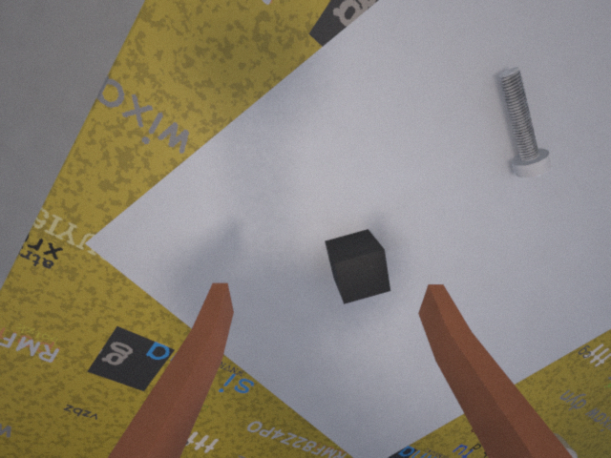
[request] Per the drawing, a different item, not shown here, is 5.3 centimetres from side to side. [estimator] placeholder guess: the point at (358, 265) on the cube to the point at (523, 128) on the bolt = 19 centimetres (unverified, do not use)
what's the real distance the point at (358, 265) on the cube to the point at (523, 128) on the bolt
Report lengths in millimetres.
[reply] 149
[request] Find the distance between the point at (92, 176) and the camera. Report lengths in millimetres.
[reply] 204
